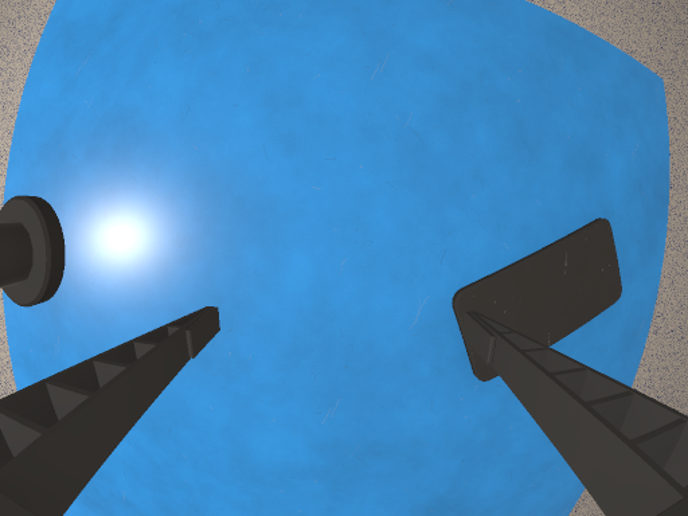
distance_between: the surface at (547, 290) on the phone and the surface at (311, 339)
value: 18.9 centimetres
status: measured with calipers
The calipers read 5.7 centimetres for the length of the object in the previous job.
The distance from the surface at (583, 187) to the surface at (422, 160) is 15.2 centimetres.
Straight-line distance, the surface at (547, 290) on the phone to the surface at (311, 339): 18.9 centimetres.
